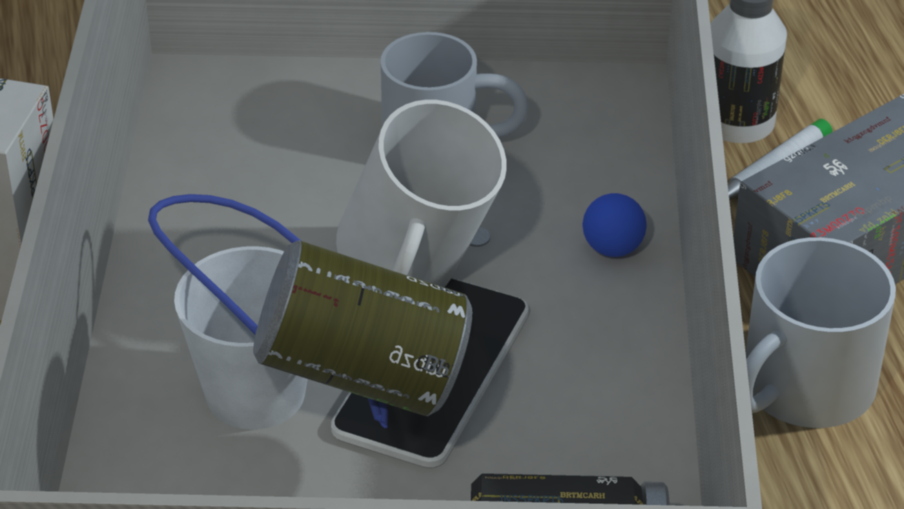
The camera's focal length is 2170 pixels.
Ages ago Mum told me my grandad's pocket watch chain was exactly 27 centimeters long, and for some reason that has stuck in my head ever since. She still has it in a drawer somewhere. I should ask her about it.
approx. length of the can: 12 centimeters
